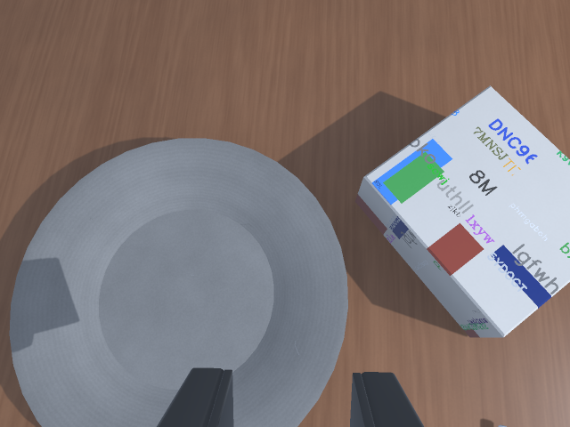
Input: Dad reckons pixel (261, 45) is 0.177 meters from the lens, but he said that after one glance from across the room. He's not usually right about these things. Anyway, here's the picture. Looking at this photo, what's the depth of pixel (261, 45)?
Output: 0.228 meters
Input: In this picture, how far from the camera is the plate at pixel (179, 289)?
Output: 0.185 meters
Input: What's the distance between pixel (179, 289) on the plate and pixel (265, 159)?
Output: 0.073 meters
